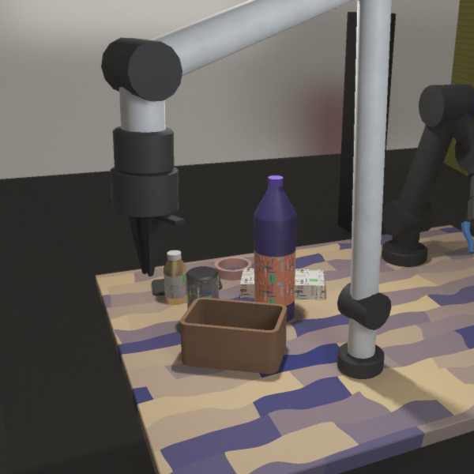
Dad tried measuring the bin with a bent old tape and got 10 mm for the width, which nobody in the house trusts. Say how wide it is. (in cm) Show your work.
Depth ≈ 113.2 cm
Opposite edges: (180, 330), (285, 340)
Size in pixels = √((285 - 180)² + (340 - 330)²) = 105 px
Focal length ≈ 610 px
True size = depth · size in pixels / focal length = 113.2 · 105 / 610 = 19.5 cm
